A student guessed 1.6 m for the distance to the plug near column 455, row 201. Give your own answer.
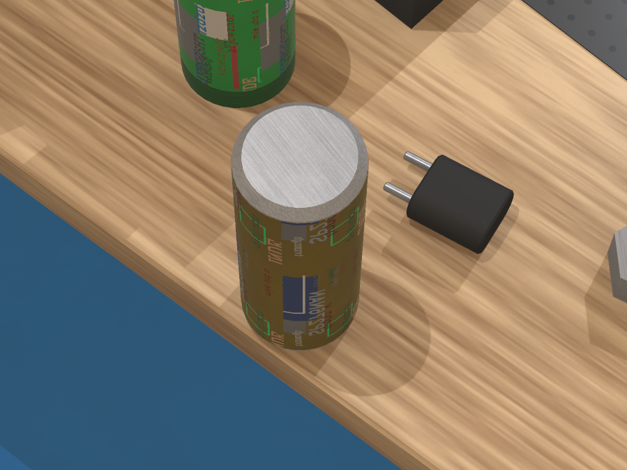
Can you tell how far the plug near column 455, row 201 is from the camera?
0.786 m

